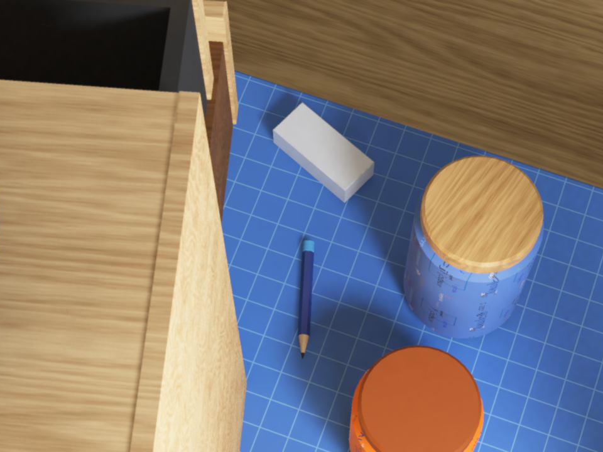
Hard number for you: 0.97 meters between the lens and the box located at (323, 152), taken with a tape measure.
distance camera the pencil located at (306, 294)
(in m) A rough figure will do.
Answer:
approx. 0.94 meters
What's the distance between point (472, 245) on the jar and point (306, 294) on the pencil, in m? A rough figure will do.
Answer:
approx. 0.16 meters
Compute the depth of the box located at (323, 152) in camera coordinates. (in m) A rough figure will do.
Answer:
0.97 meters
